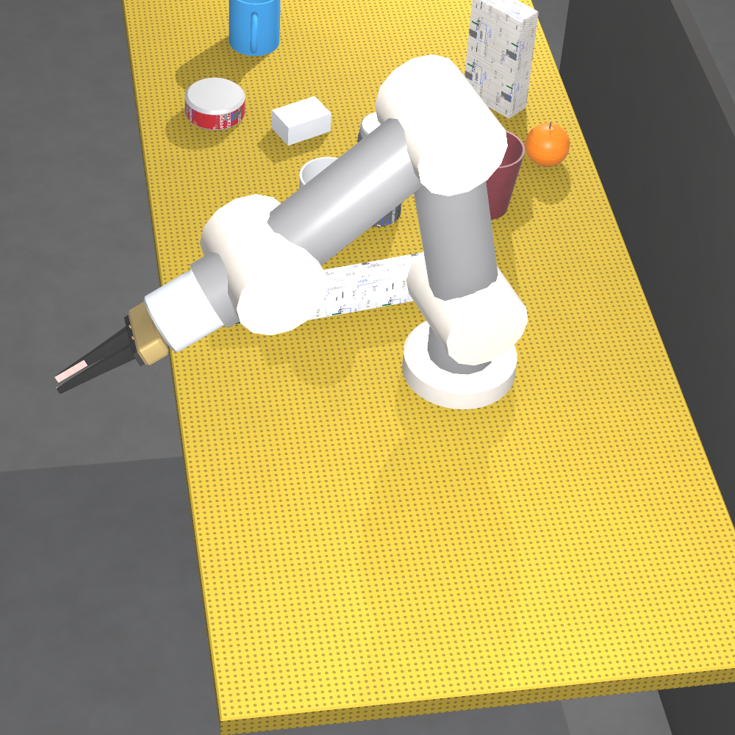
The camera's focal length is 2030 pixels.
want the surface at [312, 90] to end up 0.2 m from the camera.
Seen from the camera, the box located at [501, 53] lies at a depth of 2.85 m.
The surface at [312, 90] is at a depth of 2.93 m.
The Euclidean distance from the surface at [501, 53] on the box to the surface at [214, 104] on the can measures 0.41 m.
